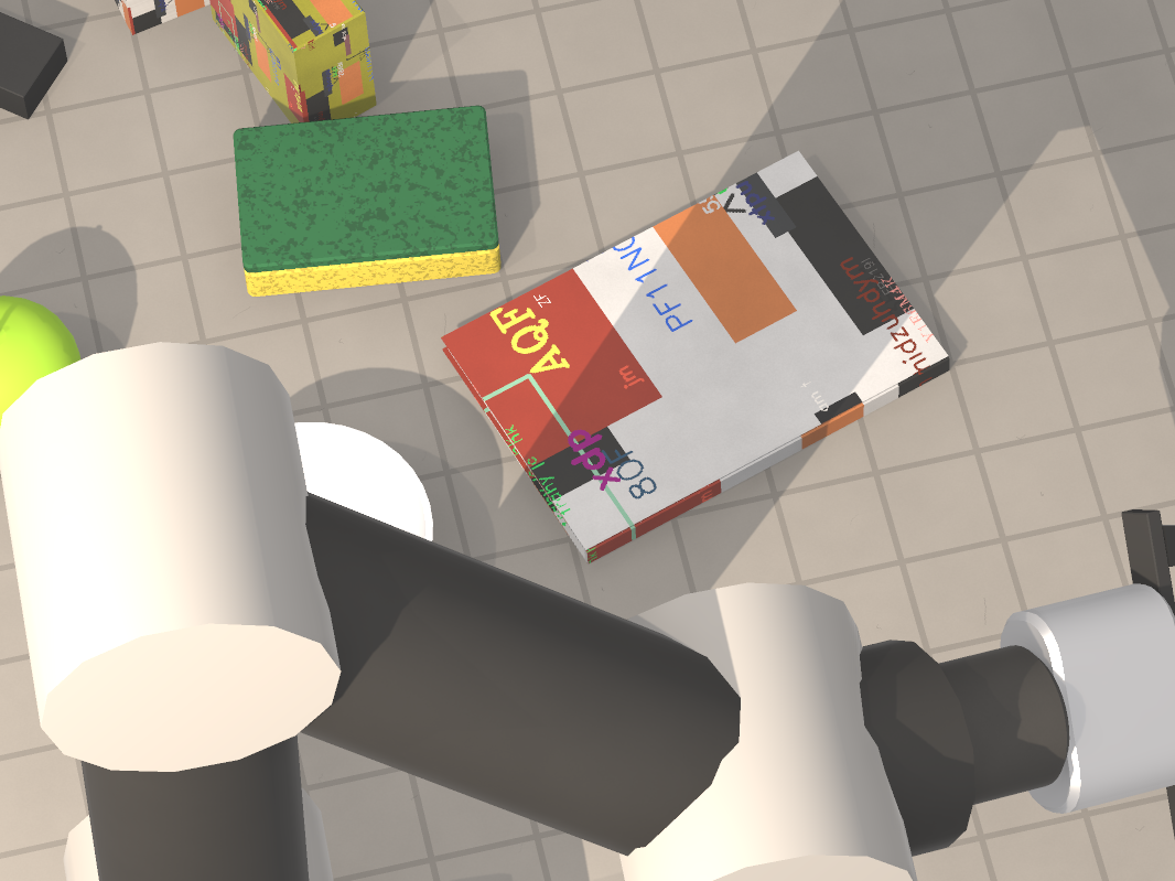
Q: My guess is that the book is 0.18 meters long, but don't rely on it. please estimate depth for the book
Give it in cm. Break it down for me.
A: True size ~ 17.8 cm
Edges: (512, 452), (875, 257)
Size in the image = sqrt((875 - 512)**2 + (452 - 257)**2) = 412 px
Focal length ~ 5950 px
Distance = focal length * true size / size in the image = 5950 * 17.8 / 412 = 257.1 cm
